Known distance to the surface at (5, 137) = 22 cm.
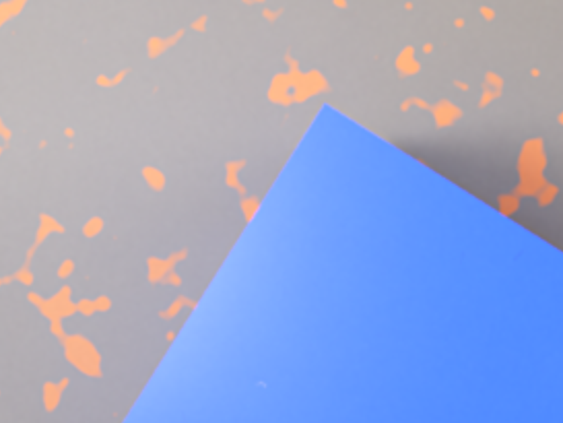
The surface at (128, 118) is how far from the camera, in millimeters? 218
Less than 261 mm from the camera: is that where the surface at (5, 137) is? yes
